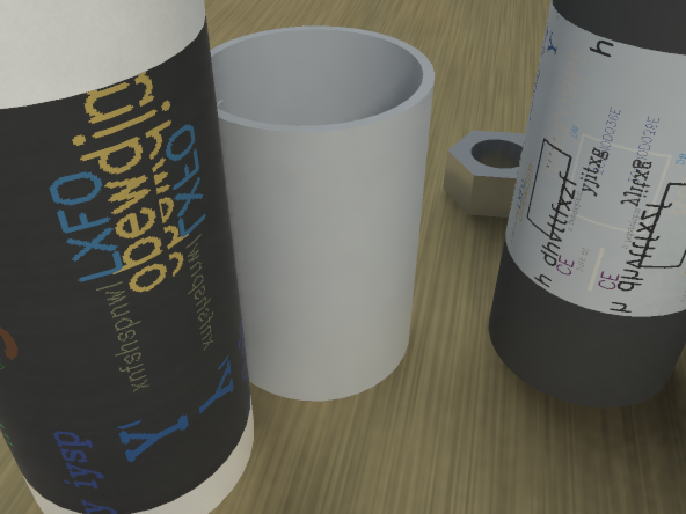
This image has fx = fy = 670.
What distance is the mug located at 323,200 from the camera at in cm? 16.8 cm
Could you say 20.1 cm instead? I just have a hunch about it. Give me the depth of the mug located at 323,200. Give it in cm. 16.8 cm
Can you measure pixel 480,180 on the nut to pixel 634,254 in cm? 11.1 cm
